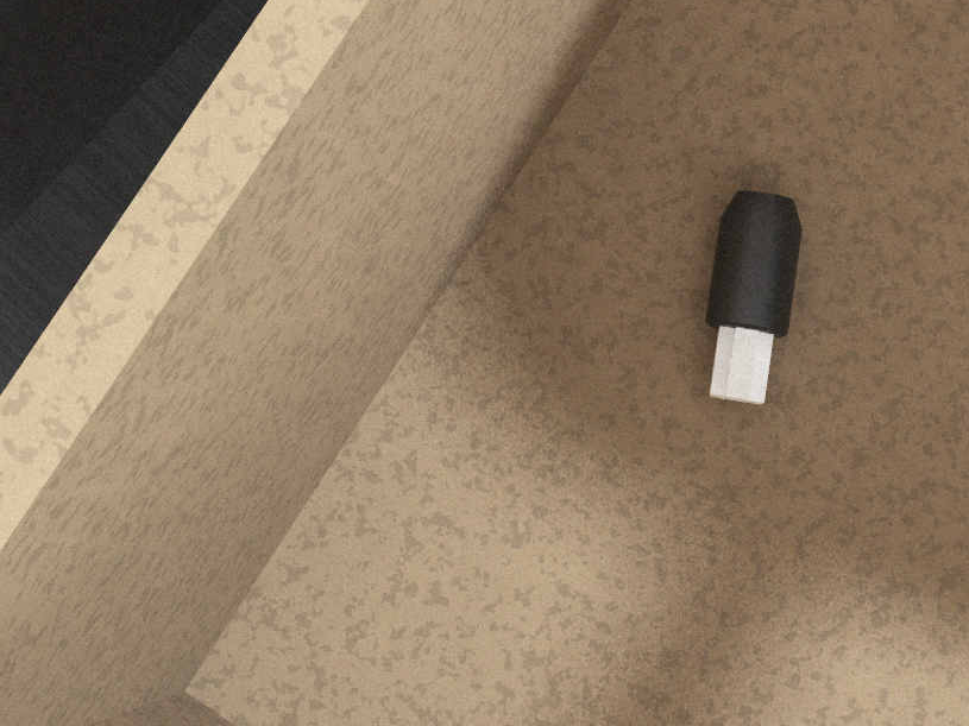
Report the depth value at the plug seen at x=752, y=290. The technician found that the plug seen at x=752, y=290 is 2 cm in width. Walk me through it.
Actual span: about 2.0 cm (given)
Opposite edges: (710, 291), (791, 302)
Span in pixels = sqrt((791 - 710)^2 + (302 - 291)^2) = 82 px
Focal length: about 2200 px
Distance from the camera = focal length * actual span / span in pixels = 2200 * 2.0 / 82 = 53.7 cm
